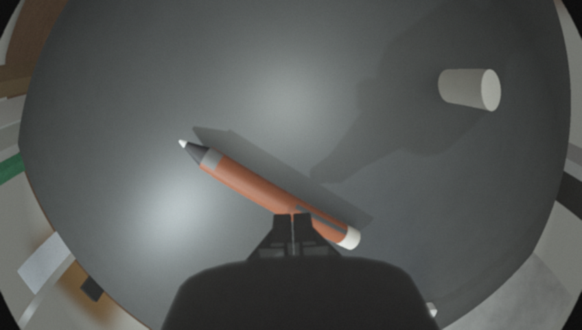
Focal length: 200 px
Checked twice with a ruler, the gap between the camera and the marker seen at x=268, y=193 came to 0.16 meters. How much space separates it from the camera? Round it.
0.16 meters.
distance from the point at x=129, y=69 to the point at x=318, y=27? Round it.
Approximately 0.19 meters.
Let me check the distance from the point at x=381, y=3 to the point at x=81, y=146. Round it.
Approximately 0.39 meters.
